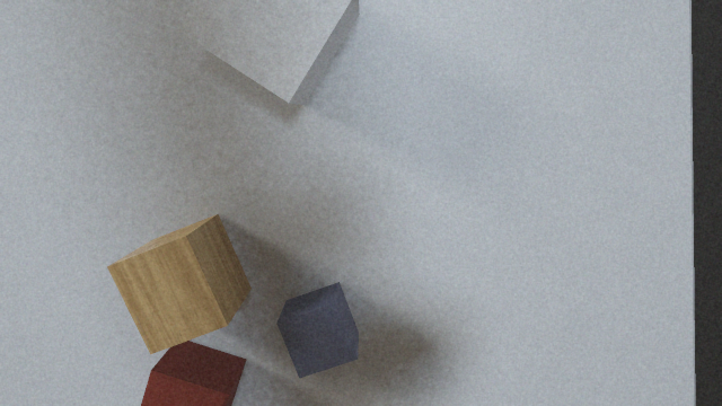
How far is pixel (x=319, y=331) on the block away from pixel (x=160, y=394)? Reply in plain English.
Looks like 0.068 metres.

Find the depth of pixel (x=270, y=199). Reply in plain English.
It's roughly 0.224 metres from the lens.

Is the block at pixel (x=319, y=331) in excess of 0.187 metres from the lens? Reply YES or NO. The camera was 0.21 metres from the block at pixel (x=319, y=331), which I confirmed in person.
YES.

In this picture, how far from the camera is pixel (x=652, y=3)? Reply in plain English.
0.211 metres.

